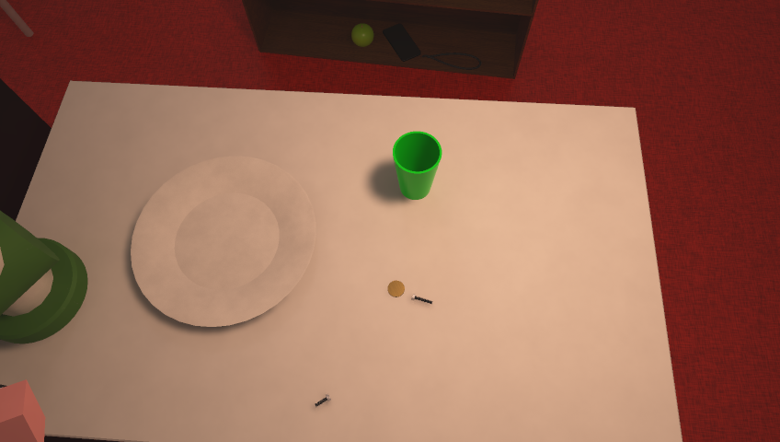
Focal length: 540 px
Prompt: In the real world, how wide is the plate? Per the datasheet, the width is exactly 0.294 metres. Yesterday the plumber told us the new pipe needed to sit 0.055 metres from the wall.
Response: 0.294 metres

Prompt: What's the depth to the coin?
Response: 0.846 metres

